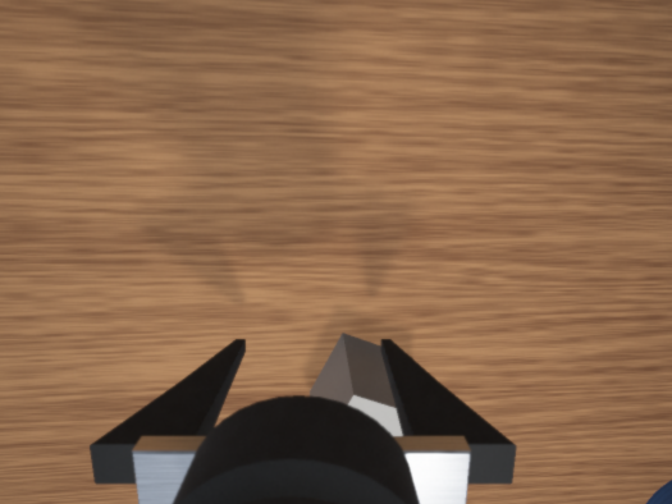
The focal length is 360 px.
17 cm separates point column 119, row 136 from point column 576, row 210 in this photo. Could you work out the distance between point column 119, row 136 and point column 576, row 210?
17 cm
